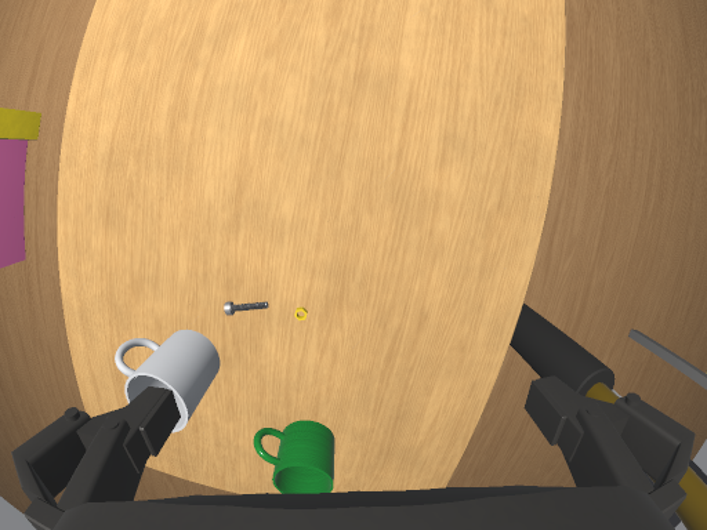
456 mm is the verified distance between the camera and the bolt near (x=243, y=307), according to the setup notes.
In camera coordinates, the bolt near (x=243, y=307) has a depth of 456 mm.
